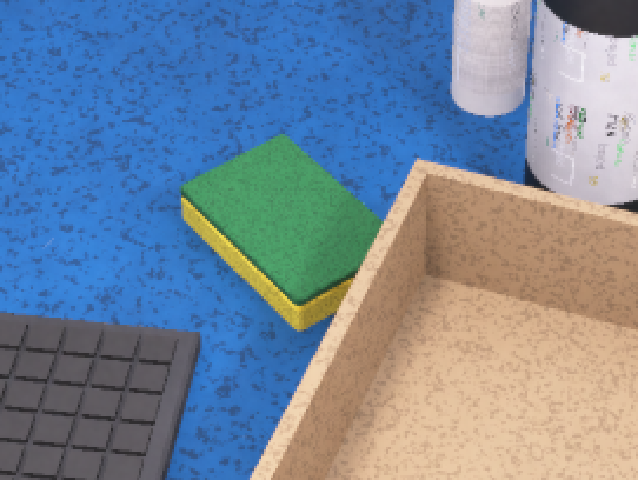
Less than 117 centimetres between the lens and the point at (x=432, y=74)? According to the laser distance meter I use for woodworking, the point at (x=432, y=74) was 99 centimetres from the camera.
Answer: Yes
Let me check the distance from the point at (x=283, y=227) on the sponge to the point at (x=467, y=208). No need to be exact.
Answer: 9 centimetres
